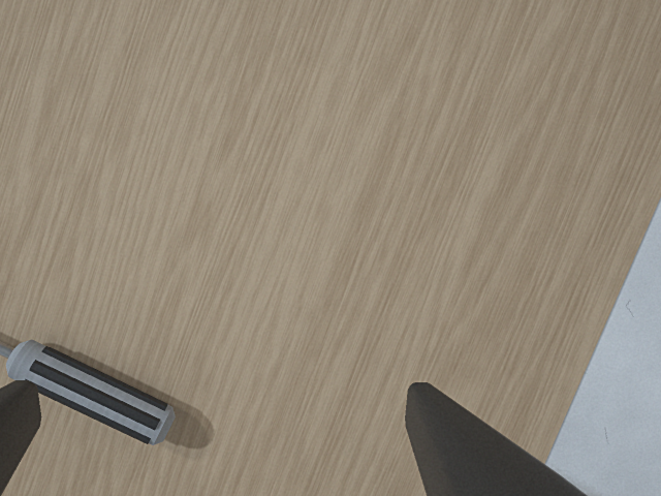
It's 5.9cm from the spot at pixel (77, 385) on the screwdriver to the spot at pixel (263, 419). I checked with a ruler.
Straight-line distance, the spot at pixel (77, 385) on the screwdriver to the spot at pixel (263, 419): 5.9cm.
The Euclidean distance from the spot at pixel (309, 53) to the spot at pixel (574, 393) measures 13.9cm.
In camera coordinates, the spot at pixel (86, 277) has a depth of 18.1cm.
